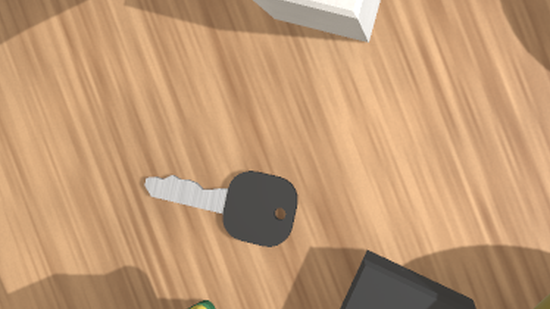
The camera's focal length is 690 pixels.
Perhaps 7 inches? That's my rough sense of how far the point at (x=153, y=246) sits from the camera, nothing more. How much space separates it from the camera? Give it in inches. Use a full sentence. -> The z-distance from the camera to the point at (x=153, y=246) is 9 inches.
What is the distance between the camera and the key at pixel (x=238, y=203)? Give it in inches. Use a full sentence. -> The distance between the lens and the key at pixel (x=238, y=203) is 9 inches.
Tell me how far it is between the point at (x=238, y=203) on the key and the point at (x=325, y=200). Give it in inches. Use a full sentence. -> As the crow flies, the point at (x=238, y=203) on the key to the point at (x=325, y=200) is 1 inch.
